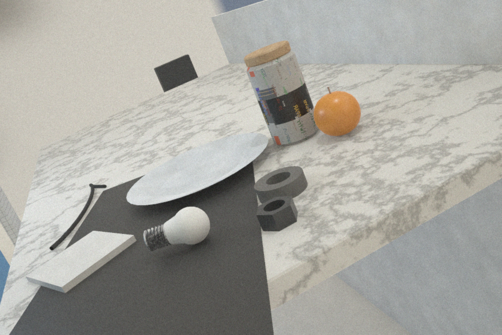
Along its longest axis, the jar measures 149 millimetres.
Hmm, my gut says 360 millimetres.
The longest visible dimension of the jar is 149 millimetres.
